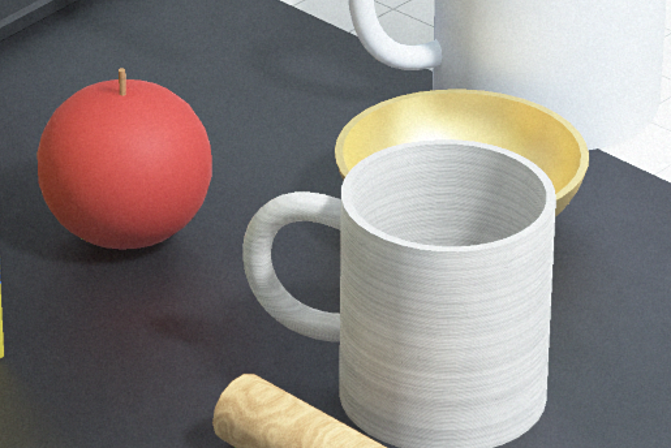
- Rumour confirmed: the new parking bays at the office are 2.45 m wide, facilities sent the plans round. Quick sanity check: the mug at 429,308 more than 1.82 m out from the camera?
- no
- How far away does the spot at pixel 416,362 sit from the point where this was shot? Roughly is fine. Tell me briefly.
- Roughly 1.16 m from the viewpoint.
